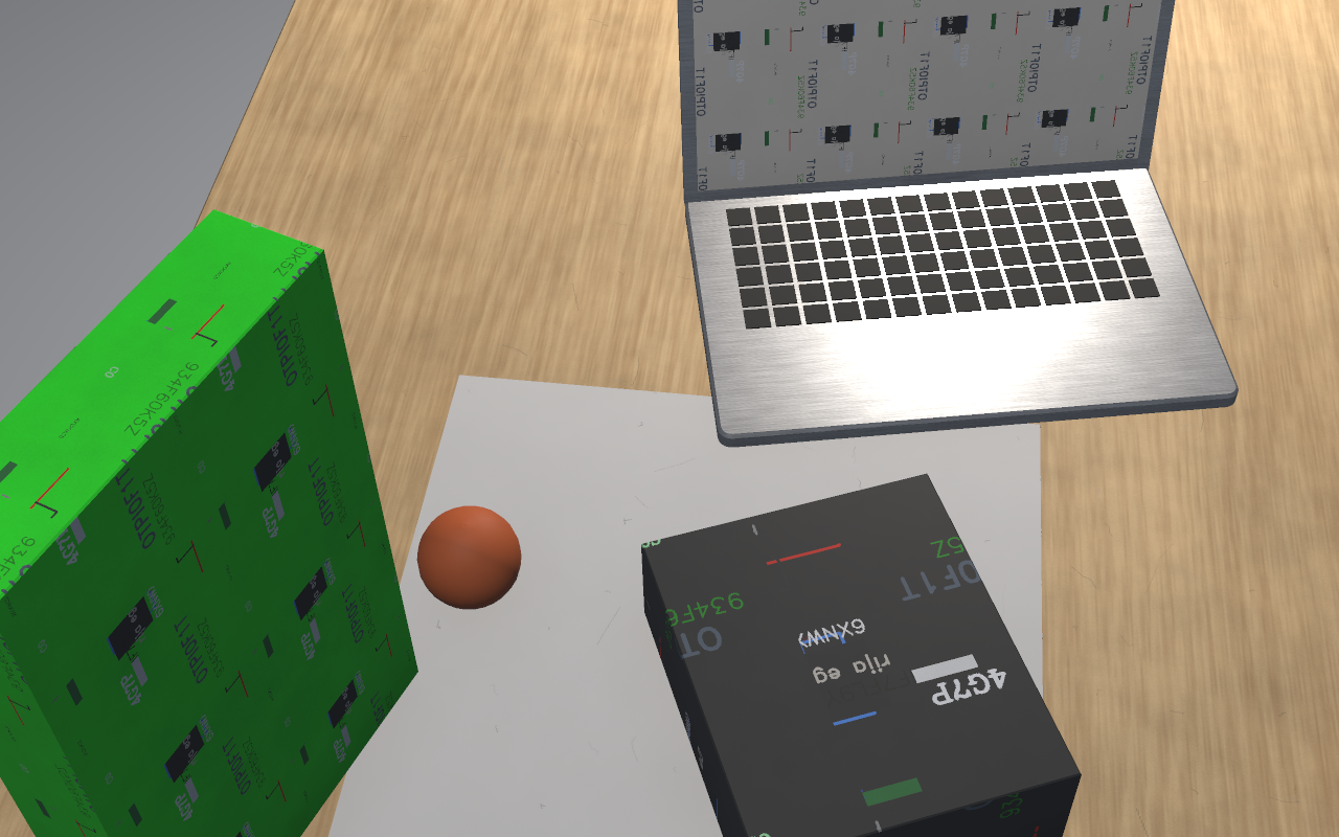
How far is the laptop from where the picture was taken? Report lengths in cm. 116.7 cm.
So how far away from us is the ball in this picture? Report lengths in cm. 94.1 cm.
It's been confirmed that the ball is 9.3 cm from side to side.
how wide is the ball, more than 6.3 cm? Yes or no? Yes.
